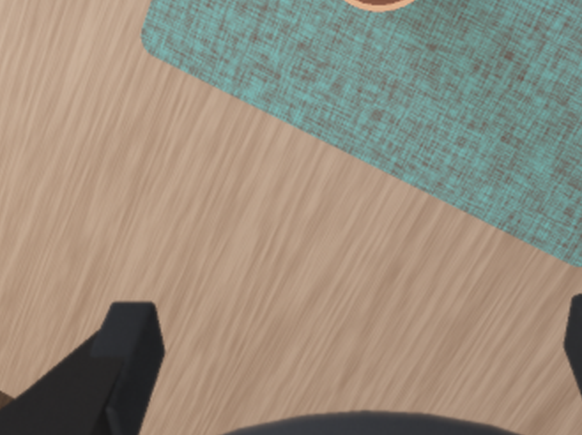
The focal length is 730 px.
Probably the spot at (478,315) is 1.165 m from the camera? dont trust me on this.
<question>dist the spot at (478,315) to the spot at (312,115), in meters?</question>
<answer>0.185 m.</answer>
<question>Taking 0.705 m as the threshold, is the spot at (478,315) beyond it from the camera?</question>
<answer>No.</answer>
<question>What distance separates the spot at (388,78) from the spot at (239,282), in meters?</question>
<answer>0.187 m.</answer>
